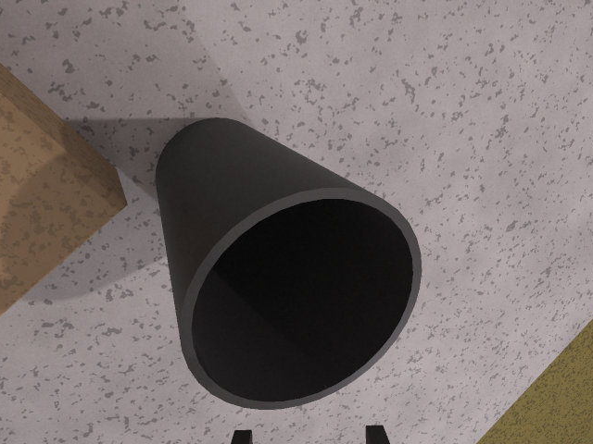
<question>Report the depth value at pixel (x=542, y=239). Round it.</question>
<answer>0.33 m</answer>
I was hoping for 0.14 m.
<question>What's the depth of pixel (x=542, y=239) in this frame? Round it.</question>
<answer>0.33 m</answer>
